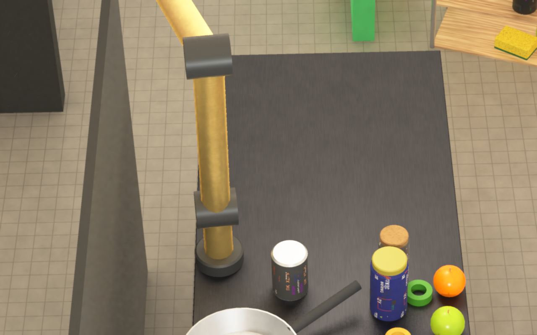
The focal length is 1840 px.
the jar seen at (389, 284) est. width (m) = 0.07
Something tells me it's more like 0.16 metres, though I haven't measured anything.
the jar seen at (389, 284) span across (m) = 0.07
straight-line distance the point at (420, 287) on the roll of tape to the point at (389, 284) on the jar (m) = 0.15
